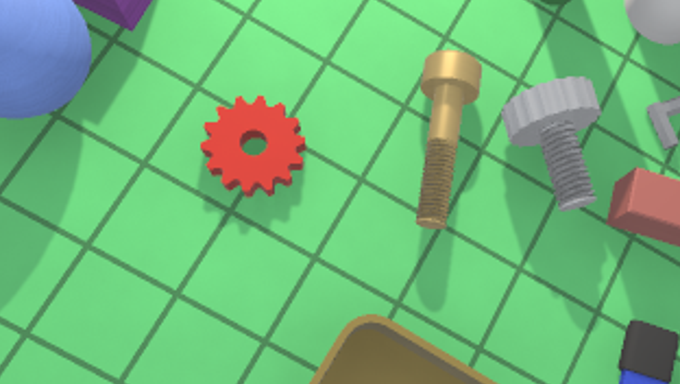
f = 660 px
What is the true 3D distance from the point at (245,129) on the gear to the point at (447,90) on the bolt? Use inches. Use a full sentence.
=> Measured in 3D, the distance from the point at (245,129) on the gear to the point at (447,90) on the bolt is 4 inches.
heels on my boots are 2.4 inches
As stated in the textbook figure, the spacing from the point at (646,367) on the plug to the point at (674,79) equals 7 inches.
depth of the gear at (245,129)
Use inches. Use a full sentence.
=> The gear at (245,129) has a depth from the camera of 14 inches.
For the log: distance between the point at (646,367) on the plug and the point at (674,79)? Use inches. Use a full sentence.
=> In the real scene, the point at (646,367) on the plug and the point at (674,79) are separated by 7 inches, point to point.
